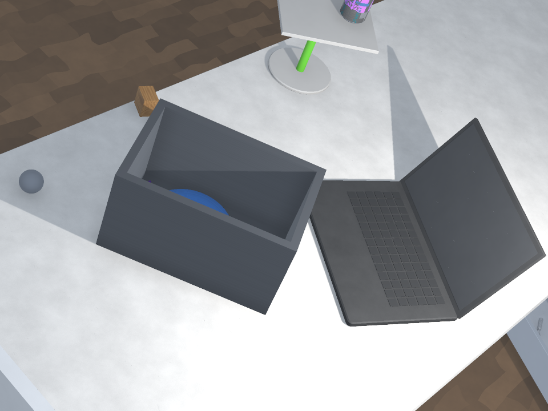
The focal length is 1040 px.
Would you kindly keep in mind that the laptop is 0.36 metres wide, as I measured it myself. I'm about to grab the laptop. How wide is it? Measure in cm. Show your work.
True size = 36.0 cm (from the question)
So the width is 36.0 cm.
